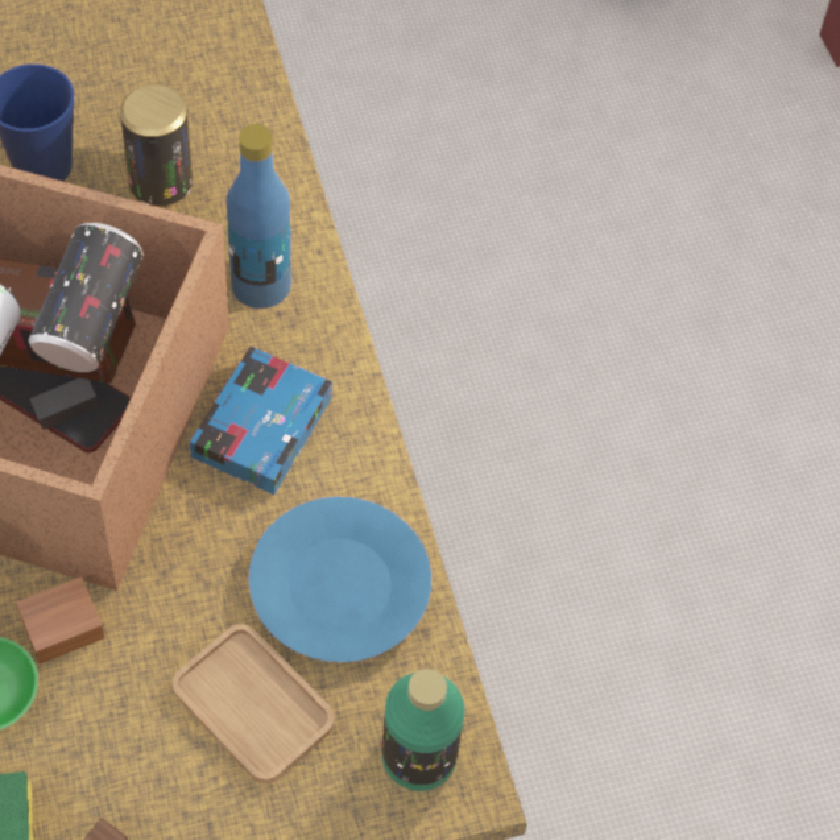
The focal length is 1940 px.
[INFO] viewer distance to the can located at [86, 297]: 1.71 meters
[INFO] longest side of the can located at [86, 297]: 0.13 meters
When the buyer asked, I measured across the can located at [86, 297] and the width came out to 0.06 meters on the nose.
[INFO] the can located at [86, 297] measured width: 0.06 meters
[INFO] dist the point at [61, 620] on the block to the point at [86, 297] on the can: 0.27 meters
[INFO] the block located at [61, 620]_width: 0.06 meters
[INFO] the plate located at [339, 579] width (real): 0.15 meters
